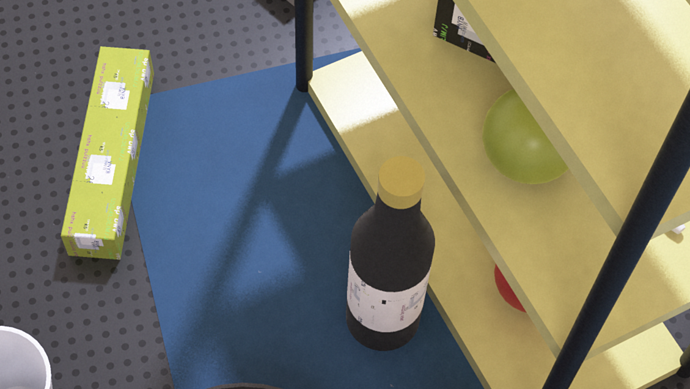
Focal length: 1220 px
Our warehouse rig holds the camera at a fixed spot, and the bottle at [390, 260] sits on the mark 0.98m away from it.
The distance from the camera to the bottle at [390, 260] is 0.98m.
